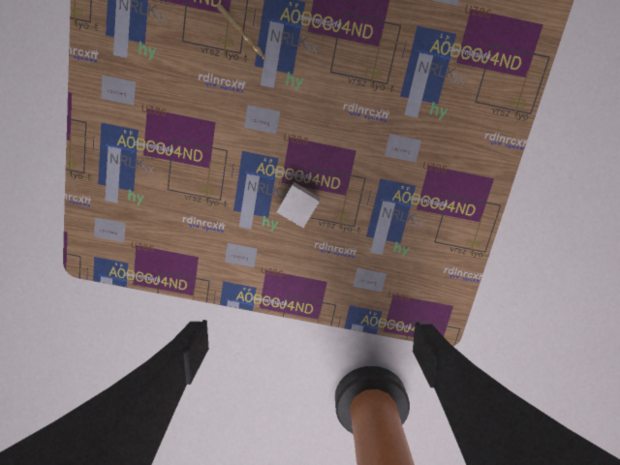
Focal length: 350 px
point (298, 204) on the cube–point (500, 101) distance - 23 cm
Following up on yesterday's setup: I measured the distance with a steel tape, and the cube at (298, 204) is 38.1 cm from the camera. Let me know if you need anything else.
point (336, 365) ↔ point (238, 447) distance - 19.4 cm
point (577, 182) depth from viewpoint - 40.5 cm
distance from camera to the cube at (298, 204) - 38.1 cm
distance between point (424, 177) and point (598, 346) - 32.6 cm
